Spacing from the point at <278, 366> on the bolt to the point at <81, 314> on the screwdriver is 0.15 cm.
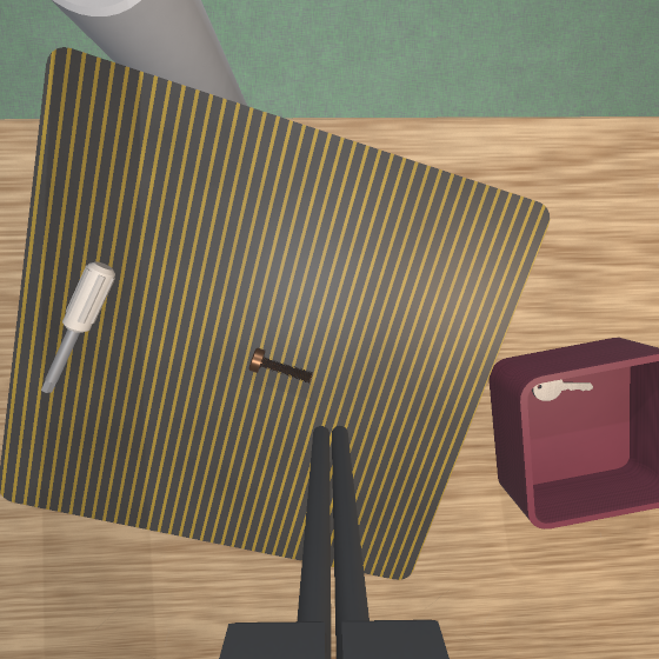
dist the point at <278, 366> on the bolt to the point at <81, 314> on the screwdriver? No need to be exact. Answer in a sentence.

It looks closer to 0.15m, so I'd double-check that 0.15 cm.

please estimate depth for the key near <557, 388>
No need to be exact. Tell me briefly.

Around 0.3m.

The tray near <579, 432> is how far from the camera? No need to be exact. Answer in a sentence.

The tray near <579, 432> sits about 0.31m away.

